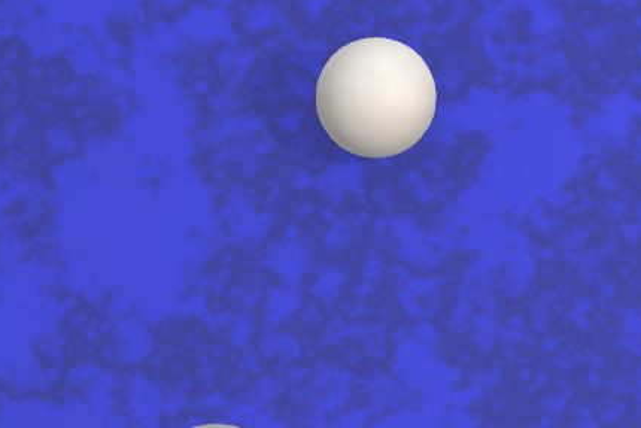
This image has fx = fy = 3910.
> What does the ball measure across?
Approximately 3.1 centimetres.
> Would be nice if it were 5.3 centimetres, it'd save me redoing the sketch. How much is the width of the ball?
Approximately 3.1 centimetres.
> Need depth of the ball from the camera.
Approximately 101.5 centimetres.
